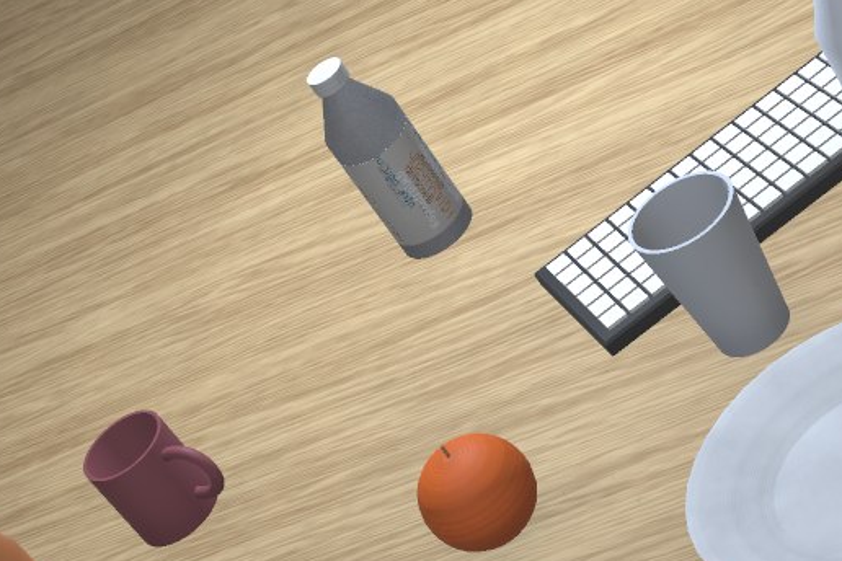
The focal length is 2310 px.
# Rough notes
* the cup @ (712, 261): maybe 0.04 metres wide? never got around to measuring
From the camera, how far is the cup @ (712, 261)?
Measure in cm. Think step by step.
Actual span ≈ 6.2 cm
Opposite edges: (669, 289), (758, 244)
Span in pixels = sqrt((758 - 669)^2 + (289 - 244)^2) = 100 px
Depth = focal length * actual span / span in pixels = 2310 * 6.2 / 100 = 143.2 cm
